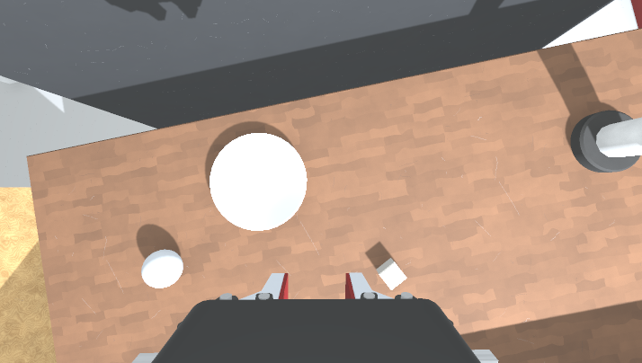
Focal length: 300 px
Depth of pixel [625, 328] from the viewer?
The camera is separated from pixel [625, 328] by 17.3 in.
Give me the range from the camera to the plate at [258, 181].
The z-distance from the camera to the plate at [258, 181] is 18.2 in.
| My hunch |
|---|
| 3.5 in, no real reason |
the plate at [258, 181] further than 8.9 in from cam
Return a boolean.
true
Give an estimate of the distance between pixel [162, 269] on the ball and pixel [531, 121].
Measured point to point, pixel [162, 269] on the ball and pixel [531, 121] are 22.7 in apart.
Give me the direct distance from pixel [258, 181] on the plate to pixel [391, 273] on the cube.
As the crow flies, pixel [258, 181] on the plate to pixel [391, 273] on the cube is 9.3 in.
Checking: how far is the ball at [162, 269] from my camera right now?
The ball at [162, 269] has a depth from the camera of 16.5 in.
